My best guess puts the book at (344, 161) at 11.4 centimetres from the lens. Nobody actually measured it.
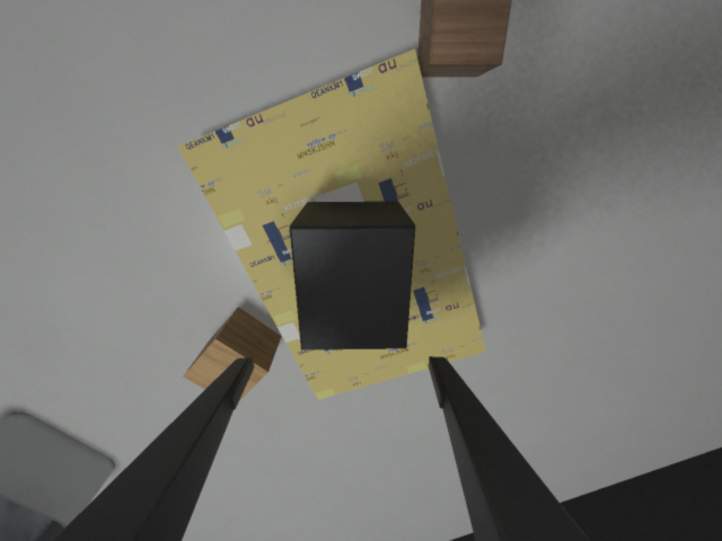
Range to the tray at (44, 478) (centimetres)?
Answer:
~22.8 centimetres
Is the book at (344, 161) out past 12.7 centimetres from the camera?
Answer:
yep
